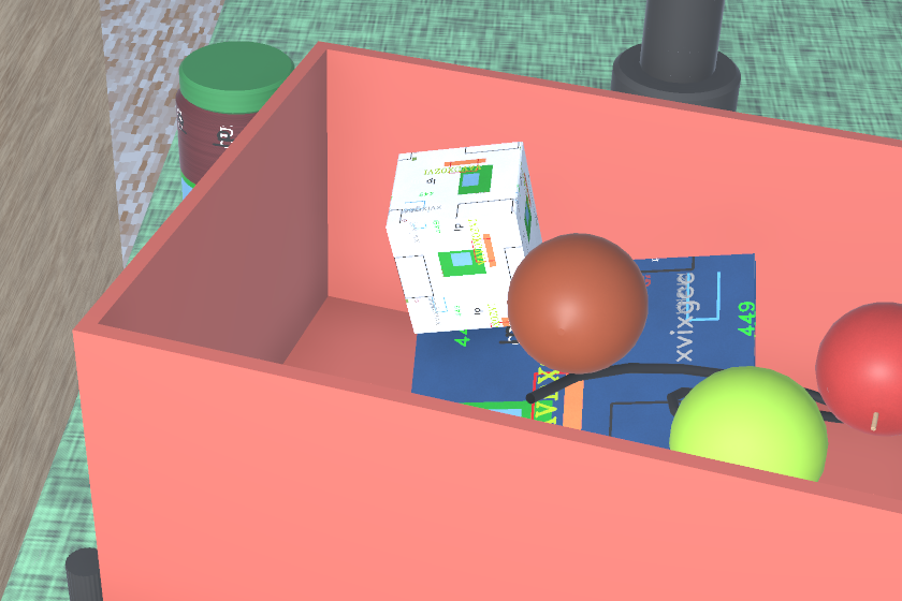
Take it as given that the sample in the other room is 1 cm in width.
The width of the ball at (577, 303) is 6 cm.
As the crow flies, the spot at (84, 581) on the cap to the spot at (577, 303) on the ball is 27 cm.
